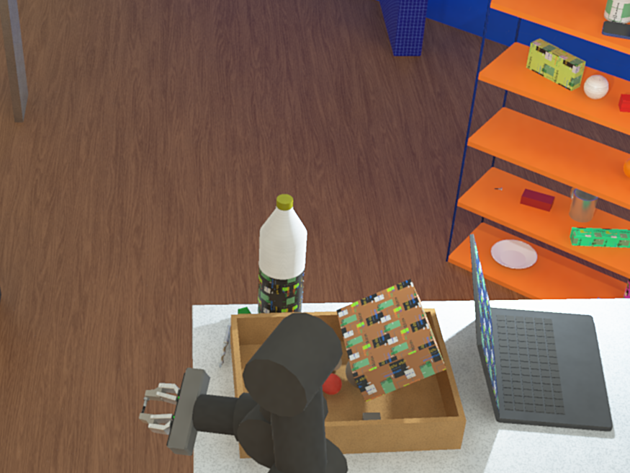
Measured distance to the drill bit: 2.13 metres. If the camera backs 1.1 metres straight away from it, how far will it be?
3.23 metres
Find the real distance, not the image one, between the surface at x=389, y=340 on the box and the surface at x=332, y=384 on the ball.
0.15 metres
